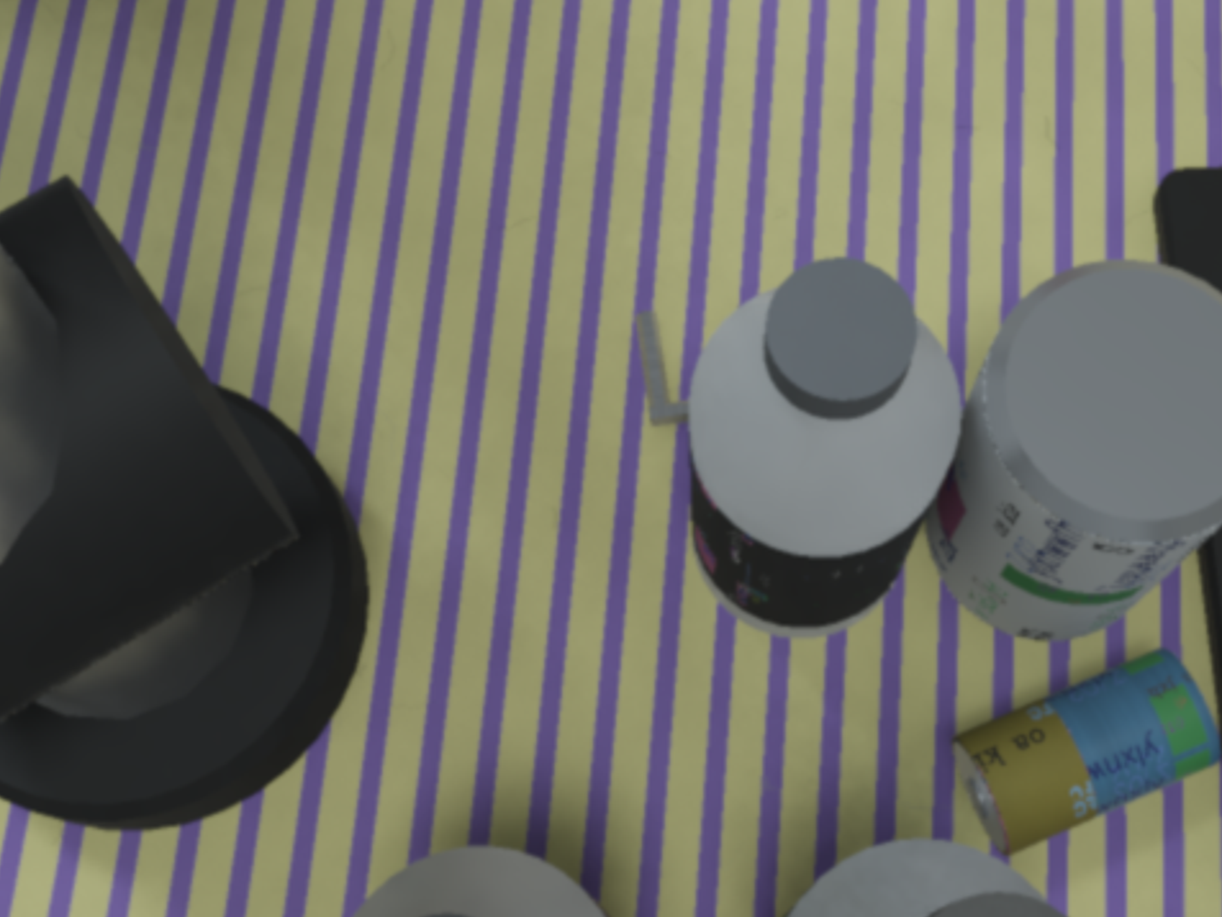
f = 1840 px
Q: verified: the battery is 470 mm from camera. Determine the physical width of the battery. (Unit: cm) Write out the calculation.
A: Distance = 47.0 cm (from the question)
Opposite edges: (1060, 689), (1112, 807)
Size in the image = sqrt((1112 - 1060)^2 + (807 - 689)^2) = 129 px
Actual size = distance * size in the image / focal length = 47.0 * 129 / 1840 = 3.3 cm
